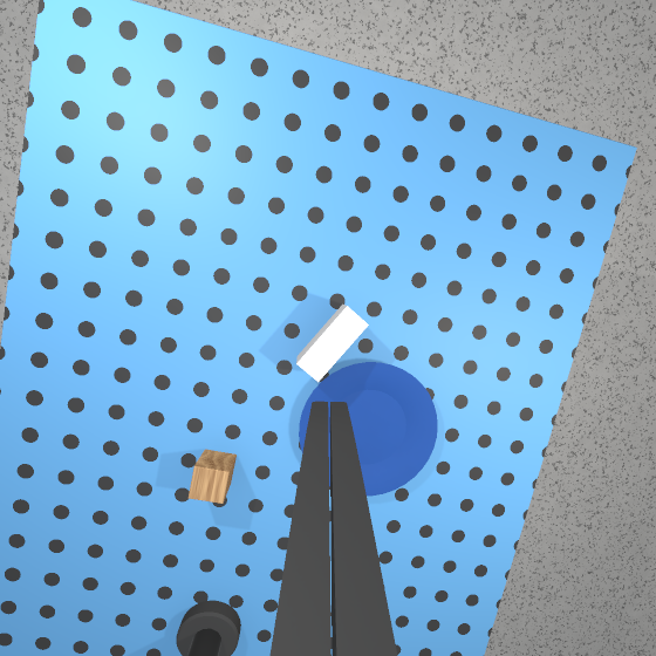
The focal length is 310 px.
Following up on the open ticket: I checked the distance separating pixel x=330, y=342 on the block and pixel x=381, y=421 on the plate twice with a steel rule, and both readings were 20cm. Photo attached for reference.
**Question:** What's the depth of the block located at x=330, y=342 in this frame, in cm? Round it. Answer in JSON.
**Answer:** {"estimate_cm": 51}

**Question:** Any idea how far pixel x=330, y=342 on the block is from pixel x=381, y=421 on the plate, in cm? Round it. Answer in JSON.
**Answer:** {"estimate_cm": 20}

